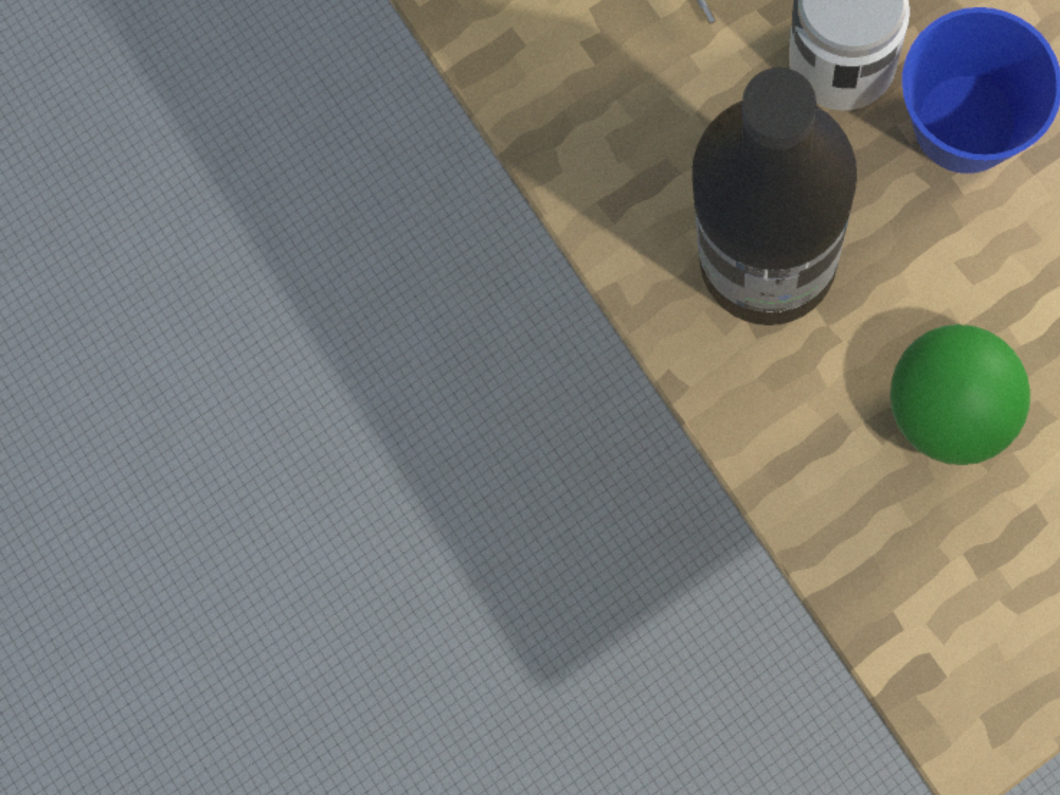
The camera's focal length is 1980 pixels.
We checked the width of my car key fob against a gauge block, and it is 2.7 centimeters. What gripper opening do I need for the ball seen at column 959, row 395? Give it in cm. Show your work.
Distance: about 100.8 cm
Edges: (910, 345), (1009, 444)
Apparent size = sqrt((1009 - 910)^2 + (444 - 345)^2) = 140 px
True size = distance * apparent size / focal length = 100.8 * 140 / 1980 = 7.1 cm
